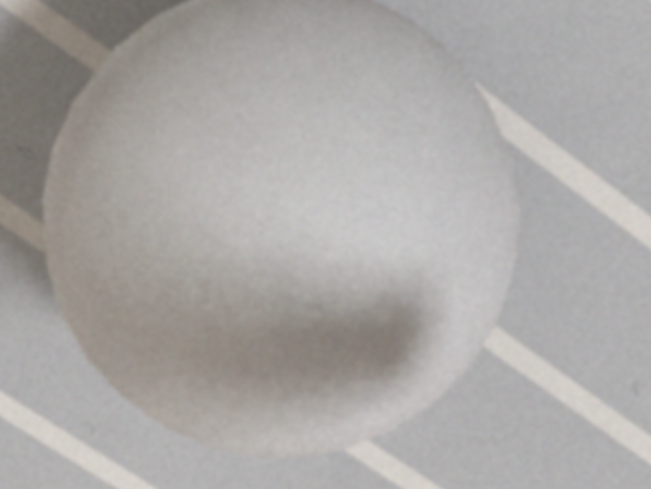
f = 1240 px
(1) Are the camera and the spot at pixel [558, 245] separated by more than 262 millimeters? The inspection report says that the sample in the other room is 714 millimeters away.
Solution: nope
